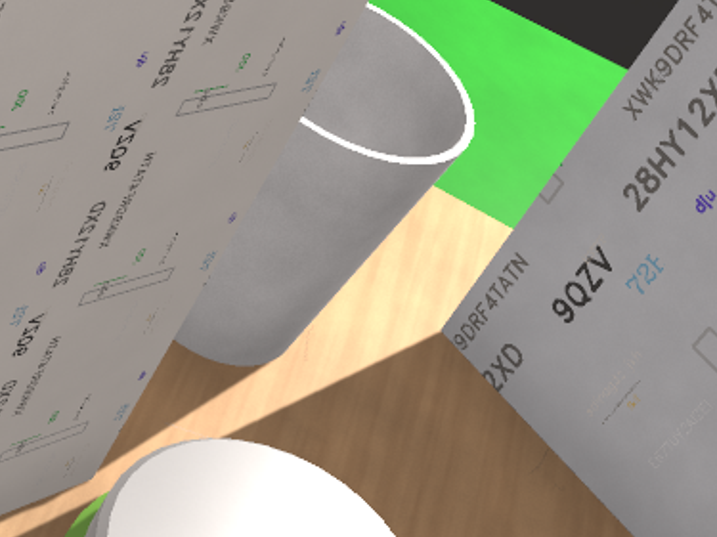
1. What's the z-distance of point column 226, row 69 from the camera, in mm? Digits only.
380
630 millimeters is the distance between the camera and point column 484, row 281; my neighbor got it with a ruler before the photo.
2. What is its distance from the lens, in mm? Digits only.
630
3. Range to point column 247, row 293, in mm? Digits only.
551
